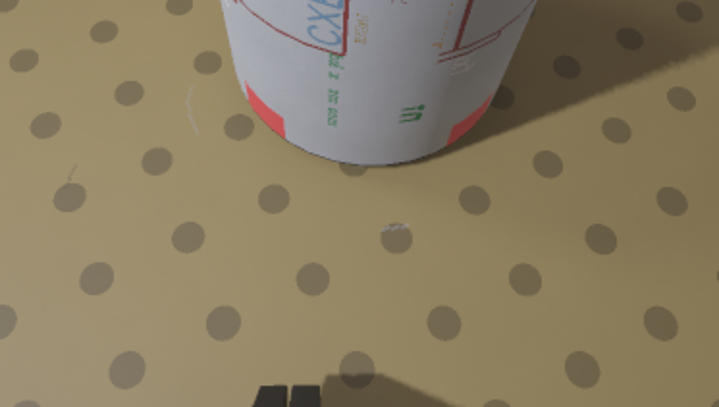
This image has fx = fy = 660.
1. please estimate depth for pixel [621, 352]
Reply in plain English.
Roughly 15.7cm.
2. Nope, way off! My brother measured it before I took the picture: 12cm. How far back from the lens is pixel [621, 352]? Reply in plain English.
It's 12cm.
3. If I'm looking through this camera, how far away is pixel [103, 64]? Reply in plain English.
The depth is 13.6cm.
